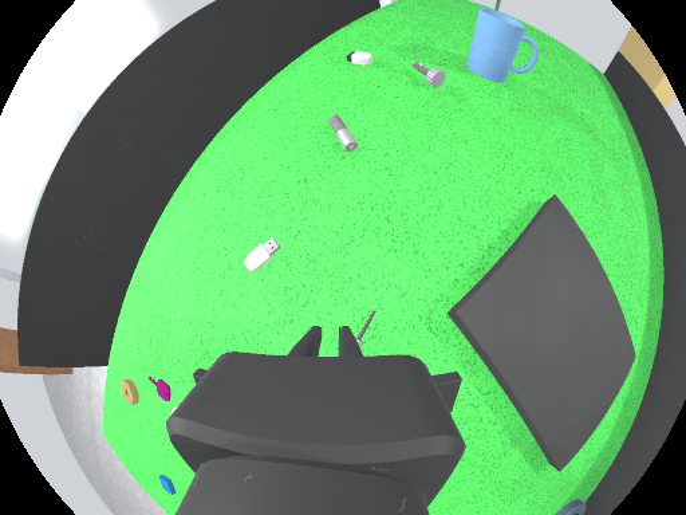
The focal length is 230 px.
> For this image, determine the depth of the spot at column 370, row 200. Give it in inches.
8.2 inches
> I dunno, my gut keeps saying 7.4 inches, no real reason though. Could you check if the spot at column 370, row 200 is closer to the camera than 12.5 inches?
yes
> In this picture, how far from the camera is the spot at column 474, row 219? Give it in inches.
7.5 inches
